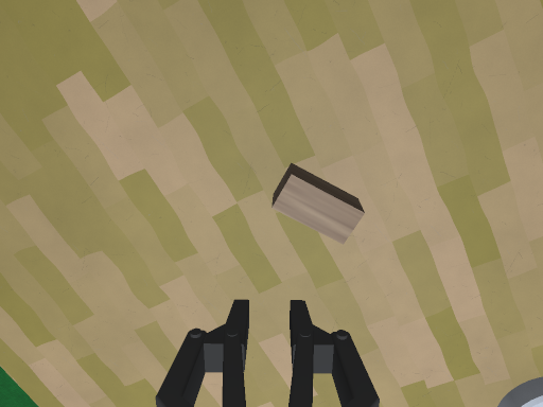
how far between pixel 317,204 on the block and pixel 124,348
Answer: Just about 22.9 centimeters.
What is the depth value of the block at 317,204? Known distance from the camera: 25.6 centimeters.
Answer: Based on your figure, 25.6 centimeters.
